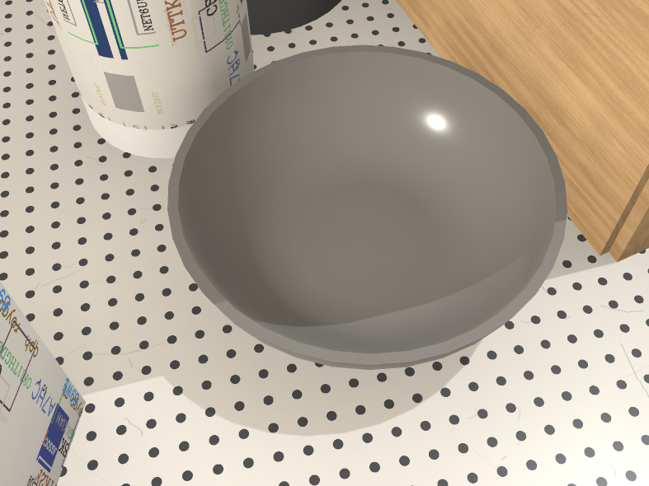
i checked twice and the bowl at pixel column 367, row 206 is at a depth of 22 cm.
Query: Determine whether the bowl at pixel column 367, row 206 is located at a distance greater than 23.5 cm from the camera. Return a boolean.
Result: False
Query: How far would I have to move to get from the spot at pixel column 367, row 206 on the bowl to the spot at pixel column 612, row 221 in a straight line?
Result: Straight line: 6.5 cm.
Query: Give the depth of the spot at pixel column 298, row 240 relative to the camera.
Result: The depth is 21.4 cm.
